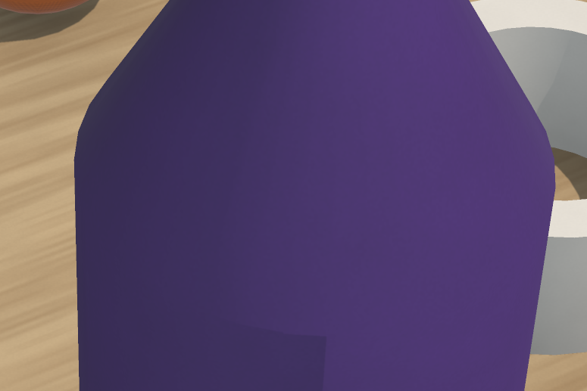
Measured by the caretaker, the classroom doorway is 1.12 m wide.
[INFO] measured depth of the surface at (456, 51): 0.452 m
